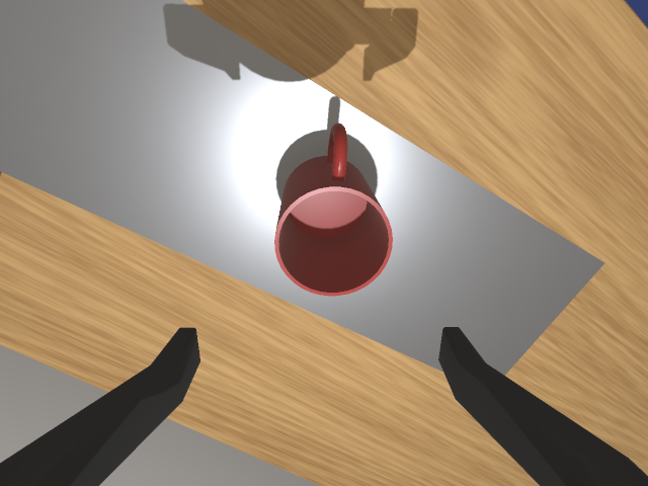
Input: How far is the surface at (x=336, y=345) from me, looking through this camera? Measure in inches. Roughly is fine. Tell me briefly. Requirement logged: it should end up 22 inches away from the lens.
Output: I'd estimate 18 inches.
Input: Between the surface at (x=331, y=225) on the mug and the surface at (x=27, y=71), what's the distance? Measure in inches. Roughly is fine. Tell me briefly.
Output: My estimate is 11 inches.
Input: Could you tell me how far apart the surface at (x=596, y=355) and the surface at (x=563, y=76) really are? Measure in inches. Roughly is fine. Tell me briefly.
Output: Roughly 14 inches in a straight line.
